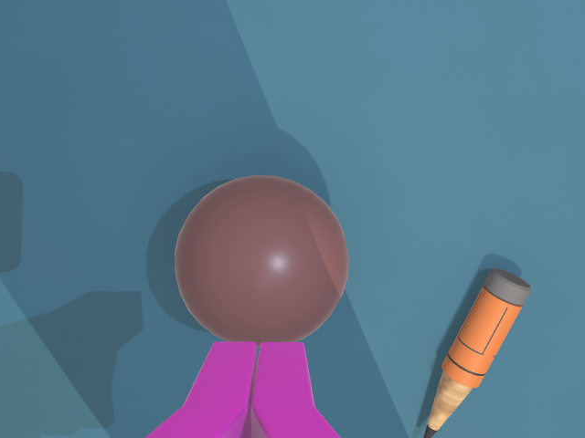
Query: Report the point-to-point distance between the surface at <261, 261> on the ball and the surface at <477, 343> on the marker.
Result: 4.5 inches
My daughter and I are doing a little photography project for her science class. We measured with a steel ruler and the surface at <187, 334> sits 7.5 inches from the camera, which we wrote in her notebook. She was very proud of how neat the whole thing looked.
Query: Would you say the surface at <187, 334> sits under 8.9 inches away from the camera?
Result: Yes
